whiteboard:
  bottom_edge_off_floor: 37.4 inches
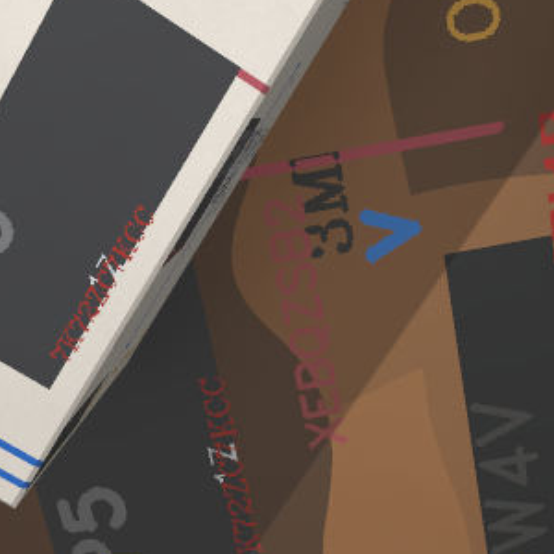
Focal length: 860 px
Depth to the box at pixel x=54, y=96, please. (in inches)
5.2 inches
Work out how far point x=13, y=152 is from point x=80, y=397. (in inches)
1.6 inches
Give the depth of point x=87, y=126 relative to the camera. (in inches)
5.3 inches
